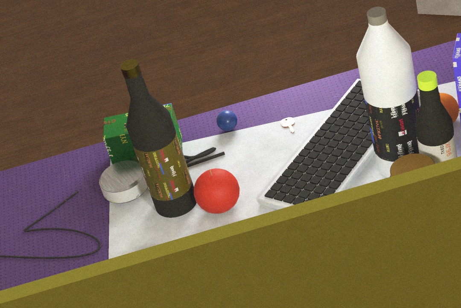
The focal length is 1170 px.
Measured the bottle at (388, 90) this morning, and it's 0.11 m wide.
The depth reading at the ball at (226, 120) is 2.77 m.
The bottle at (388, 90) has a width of 0.11 m.
